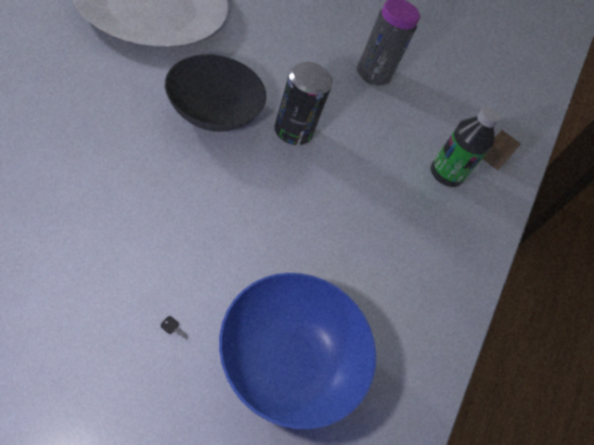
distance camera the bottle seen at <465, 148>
About 32.1 in.
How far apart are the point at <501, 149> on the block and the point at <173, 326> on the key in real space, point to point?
About 24.6 in.
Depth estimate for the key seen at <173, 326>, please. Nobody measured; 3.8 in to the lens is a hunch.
About 25.3 in.
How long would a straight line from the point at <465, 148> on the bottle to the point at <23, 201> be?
About 25 in.
